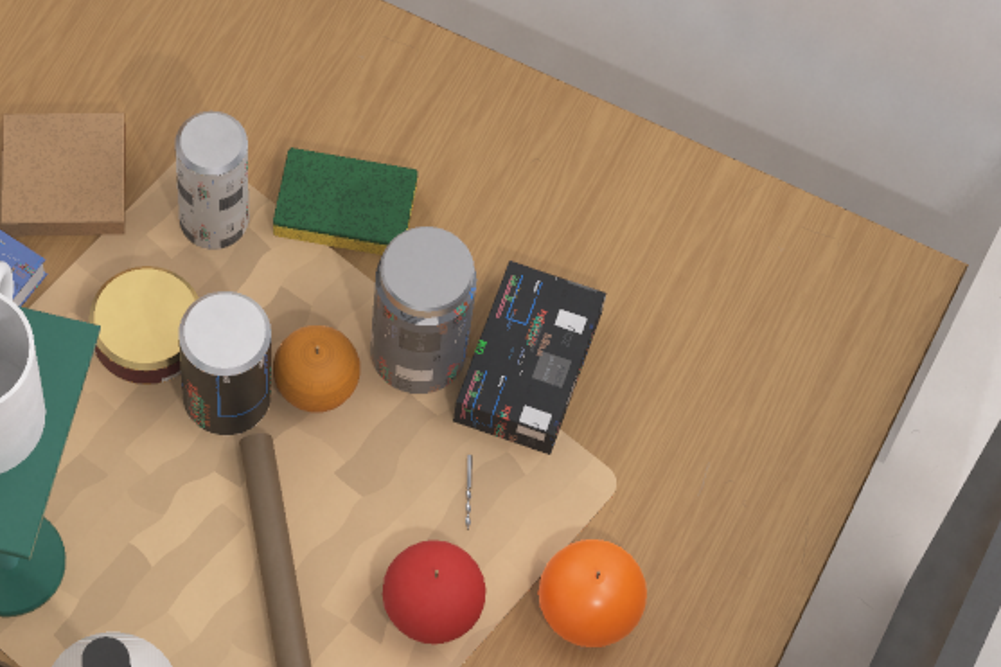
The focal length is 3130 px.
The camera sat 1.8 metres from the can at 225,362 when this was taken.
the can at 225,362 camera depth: 1.8 metres
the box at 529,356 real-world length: 0.1 metres
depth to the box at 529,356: 1.87 metres
